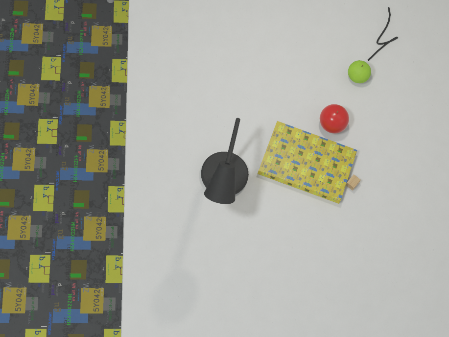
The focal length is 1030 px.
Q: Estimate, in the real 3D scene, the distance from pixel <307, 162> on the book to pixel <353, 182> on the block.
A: About 0.14 m.
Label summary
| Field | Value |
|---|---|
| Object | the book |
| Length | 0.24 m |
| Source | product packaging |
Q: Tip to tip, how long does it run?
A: It's 0.24 m long.
